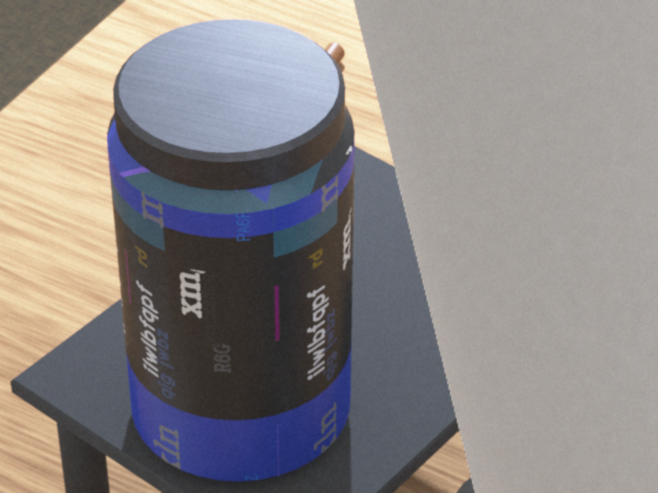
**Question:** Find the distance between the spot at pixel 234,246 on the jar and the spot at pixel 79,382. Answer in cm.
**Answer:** about 14.2 centimeters

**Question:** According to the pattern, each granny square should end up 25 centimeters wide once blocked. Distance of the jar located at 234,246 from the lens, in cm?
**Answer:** about 61.6 centimeters

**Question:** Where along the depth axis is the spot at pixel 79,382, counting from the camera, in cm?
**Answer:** about 73.3 centimeters

